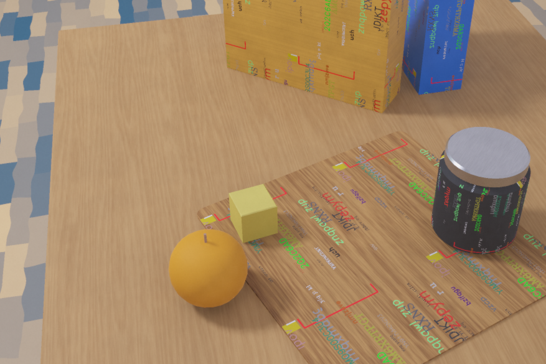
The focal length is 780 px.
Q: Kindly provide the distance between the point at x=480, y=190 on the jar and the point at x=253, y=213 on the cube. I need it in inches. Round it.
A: 9 in
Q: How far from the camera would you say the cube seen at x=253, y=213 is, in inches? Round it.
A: 32 in
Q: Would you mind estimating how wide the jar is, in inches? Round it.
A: 3 in
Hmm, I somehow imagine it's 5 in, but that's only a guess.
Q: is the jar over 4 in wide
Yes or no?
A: no
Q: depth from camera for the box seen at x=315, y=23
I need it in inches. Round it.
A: 39 in
